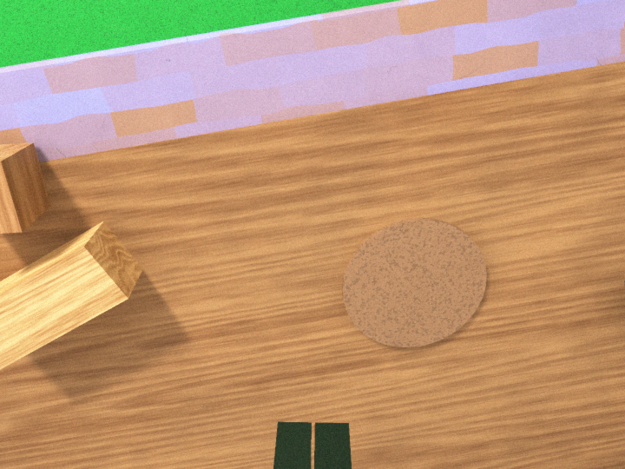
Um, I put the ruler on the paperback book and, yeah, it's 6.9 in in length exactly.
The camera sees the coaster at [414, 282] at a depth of 13 in.
